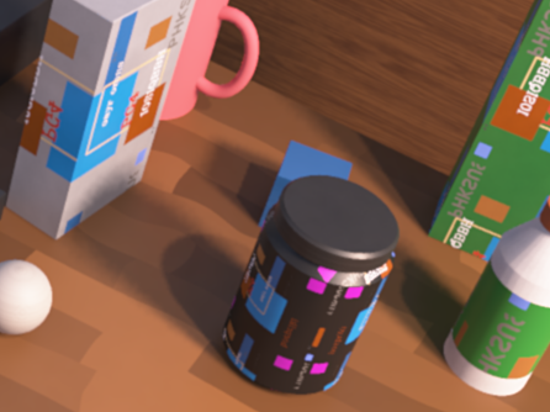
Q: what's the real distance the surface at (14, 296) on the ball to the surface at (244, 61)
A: The vector from the surface at (14, 296) on the ball to the surface at (244, 61) has a length of 29.3 centimeters.
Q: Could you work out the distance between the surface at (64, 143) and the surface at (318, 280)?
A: The direct distance between the surface at (64, 143) and the surface at (318, 280) works out to 18.4 centimeters.
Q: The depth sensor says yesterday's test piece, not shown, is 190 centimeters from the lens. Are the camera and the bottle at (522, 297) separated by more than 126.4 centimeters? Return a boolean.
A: False
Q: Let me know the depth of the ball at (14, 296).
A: Seen from the camera, the ball at (14, 296) lies at a depth of 75.8 centimeters.
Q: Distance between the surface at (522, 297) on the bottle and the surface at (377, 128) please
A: The 3D distance between the surface at (522, 297) on the bottle and the surface at (377, 128) comes to 62.2 centimeters.
